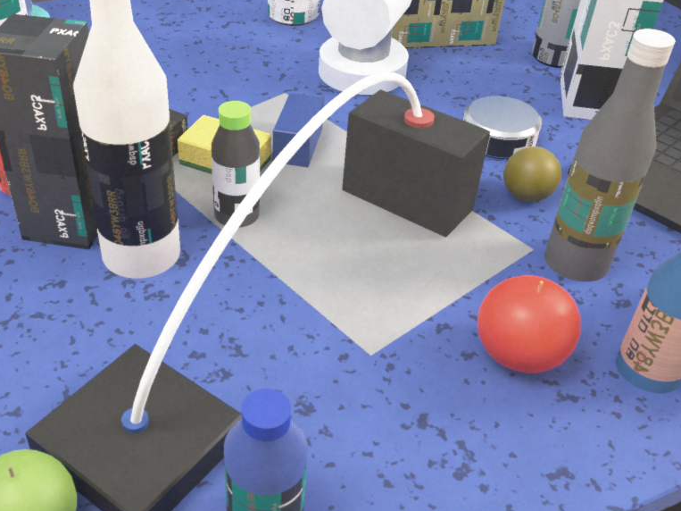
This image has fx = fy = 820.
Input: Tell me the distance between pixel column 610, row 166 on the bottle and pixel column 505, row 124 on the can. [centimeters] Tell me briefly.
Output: Estimated: 23.2 cm.
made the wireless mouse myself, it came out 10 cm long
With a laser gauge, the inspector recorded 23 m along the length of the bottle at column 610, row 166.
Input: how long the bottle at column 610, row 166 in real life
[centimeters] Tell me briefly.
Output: Roughly 23.4 cm. The 23 m figure must have the wrong number or unit.
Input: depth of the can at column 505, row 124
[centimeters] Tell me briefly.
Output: 90.1 cm.
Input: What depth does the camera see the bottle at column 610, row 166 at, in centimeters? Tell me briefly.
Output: 68 cm.
